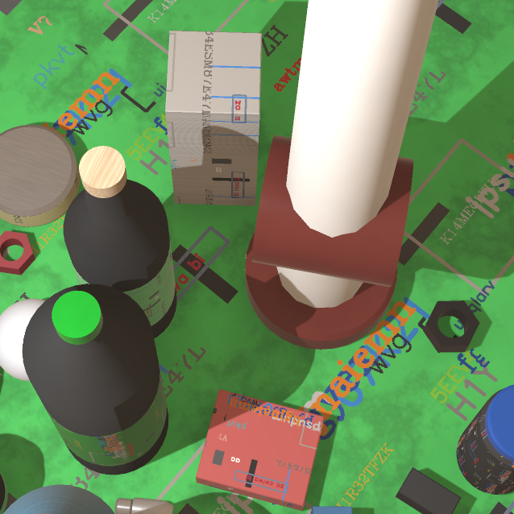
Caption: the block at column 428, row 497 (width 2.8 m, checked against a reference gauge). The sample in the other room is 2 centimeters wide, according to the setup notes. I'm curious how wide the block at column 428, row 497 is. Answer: About 2.8 centimeters, going by the photo. Is 2.8 m a typo?
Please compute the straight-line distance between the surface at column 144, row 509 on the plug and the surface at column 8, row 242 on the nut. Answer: 25.5 centimeters
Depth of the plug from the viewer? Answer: 108.6 centimeters
